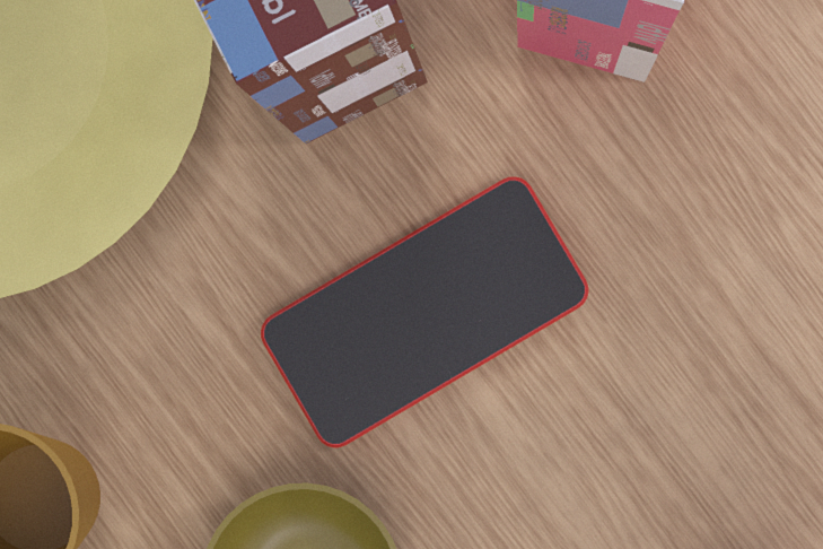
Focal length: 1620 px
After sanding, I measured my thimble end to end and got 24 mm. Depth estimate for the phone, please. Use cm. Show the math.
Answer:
Physical span ~ 15.7 cm
Edges: (291, 390), (557, 233)
Span in pixels = sqrt((557 - 291)**2 + (390 - 233)**2) = 309 px
Depth = focal length * physical span / span in pixels = 1620 * 15.7 / 309 = 82.3 cm
